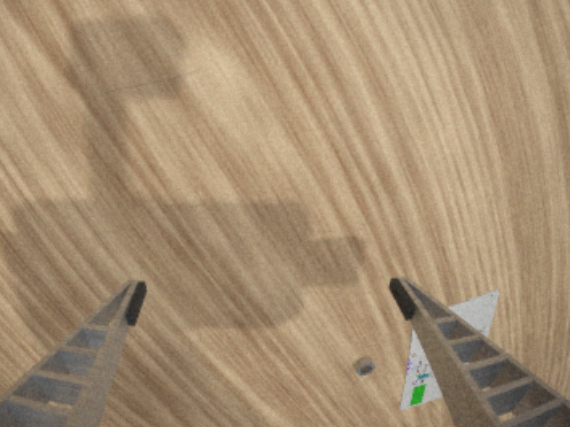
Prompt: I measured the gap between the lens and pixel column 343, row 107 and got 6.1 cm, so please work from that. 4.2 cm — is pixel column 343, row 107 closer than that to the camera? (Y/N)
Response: N

